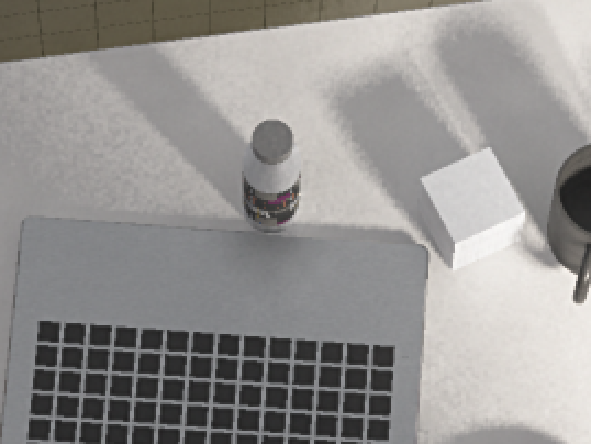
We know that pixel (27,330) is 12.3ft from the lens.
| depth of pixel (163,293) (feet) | 12.3 |
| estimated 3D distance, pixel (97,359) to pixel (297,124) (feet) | 1 |
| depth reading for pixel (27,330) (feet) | 12.3 |
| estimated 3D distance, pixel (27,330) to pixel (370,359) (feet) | 1 |
